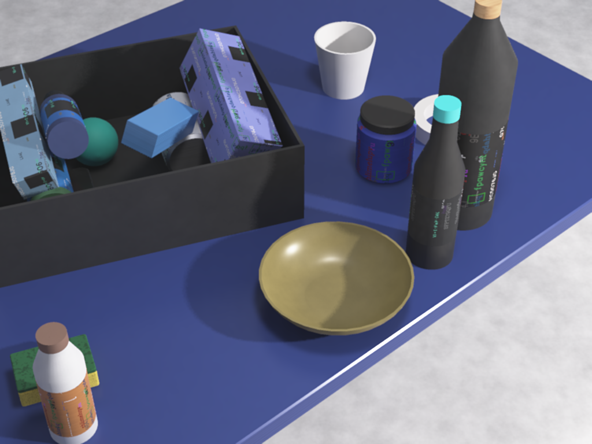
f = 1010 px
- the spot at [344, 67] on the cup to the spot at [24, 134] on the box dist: 19 in
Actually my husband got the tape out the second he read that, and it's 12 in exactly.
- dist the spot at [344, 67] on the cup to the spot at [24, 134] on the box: 12 in
